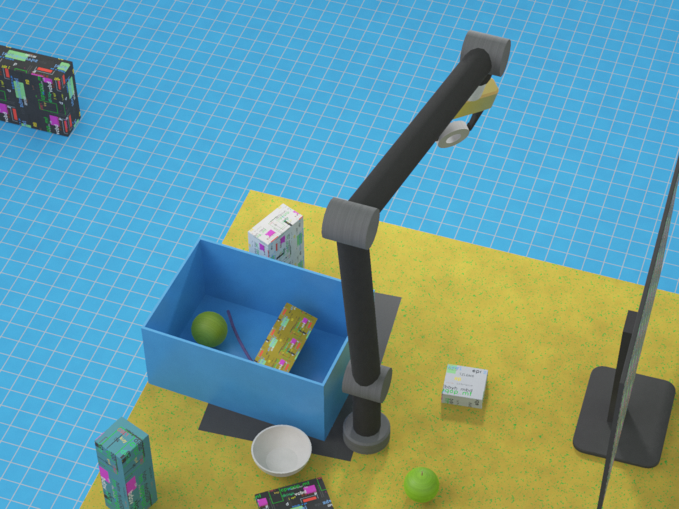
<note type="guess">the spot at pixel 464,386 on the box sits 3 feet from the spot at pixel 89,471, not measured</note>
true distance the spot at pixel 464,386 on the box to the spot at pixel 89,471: 4.1 feet
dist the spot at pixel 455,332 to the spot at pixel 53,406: 4.4 feet
